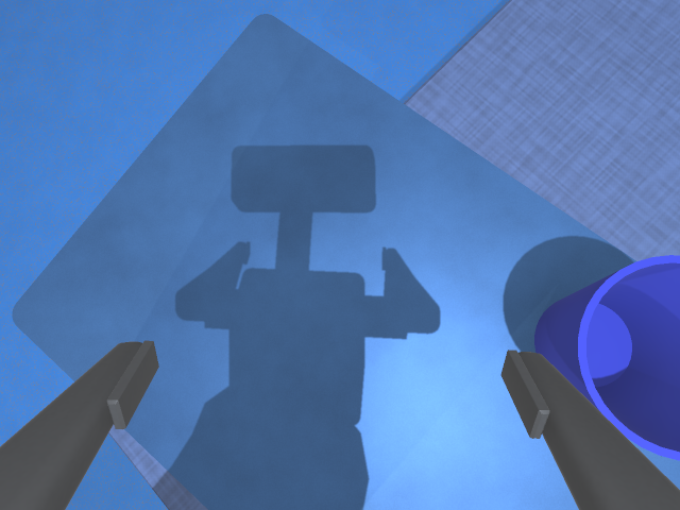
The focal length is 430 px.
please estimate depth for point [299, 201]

Around 263 mm.

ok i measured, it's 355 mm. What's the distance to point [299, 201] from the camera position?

355 mm.

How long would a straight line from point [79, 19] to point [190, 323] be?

Around 1548 mm.

